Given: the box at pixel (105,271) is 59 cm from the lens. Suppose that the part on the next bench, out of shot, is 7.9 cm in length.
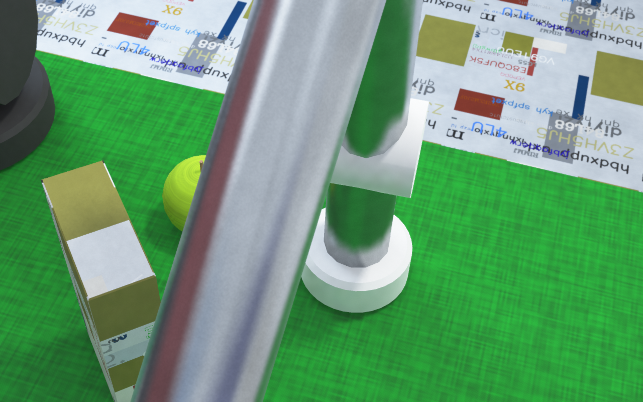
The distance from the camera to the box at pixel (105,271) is 59 cm.
